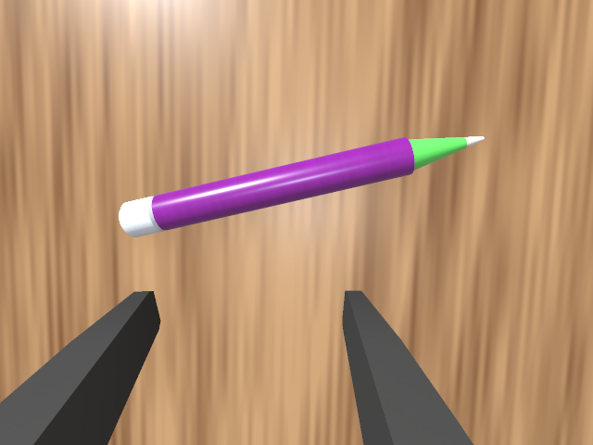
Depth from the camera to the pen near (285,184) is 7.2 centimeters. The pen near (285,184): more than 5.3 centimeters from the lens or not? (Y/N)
Y
